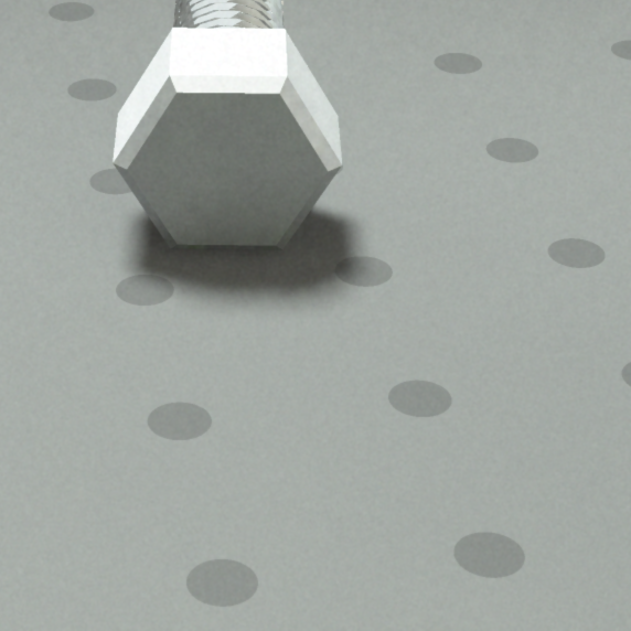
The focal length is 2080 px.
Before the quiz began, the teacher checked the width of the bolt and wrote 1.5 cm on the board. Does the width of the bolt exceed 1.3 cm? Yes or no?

Yes

